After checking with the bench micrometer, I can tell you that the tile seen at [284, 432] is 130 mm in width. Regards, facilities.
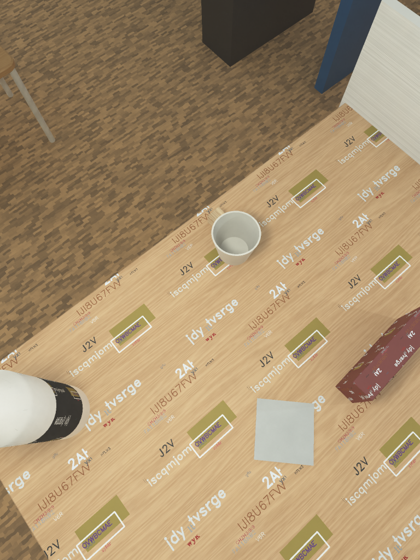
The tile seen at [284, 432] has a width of 130 mm.
